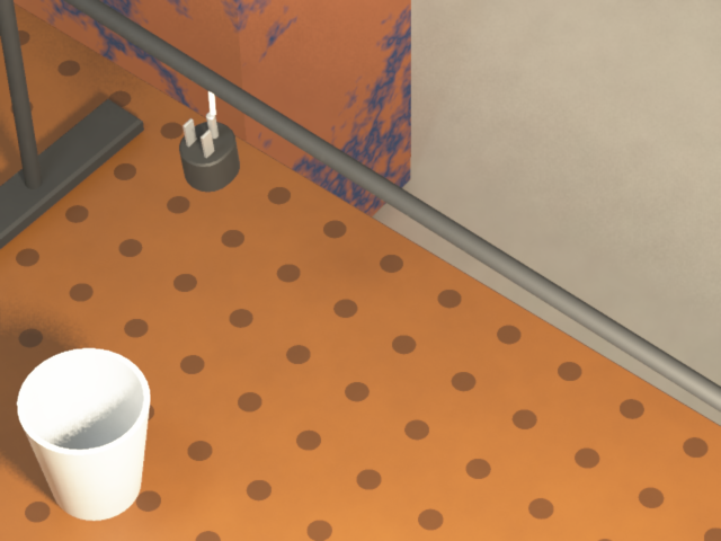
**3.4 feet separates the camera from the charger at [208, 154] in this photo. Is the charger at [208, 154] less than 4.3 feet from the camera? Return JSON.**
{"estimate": true}

